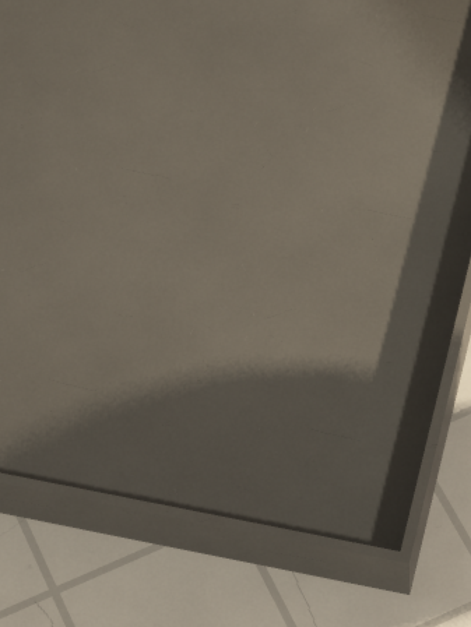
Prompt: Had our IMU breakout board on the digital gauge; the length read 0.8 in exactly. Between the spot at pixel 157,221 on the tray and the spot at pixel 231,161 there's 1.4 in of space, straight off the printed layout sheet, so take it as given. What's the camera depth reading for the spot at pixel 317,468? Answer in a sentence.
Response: That's 31.5 in.

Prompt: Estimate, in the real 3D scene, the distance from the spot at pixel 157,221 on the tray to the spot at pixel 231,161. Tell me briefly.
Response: Based on your figure, 1.4 in.

